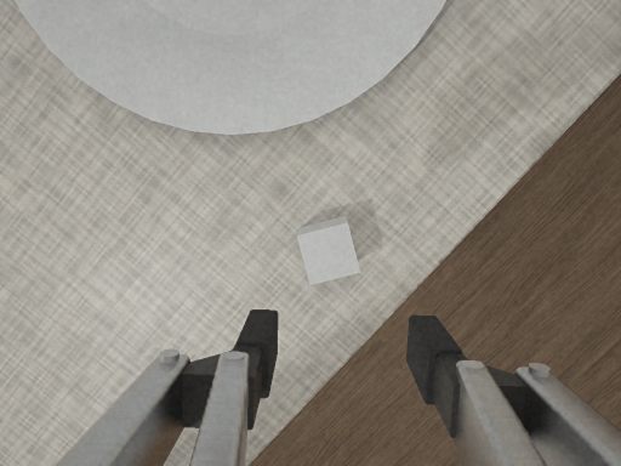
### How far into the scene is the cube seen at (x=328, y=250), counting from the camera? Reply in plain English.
The distance from the camera to the cube seen at (x=328, y=250) is 26.2 cm.

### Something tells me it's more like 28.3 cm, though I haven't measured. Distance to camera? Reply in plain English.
The cube seen at (x=328, y=250) sits 26.2 cm from the camera.

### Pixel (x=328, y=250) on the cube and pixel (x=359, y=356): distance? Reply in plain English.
As the crow flies, pixel (x=328, y=250) on the cube to pixel (x=359, y=356) is 77.4 cm.

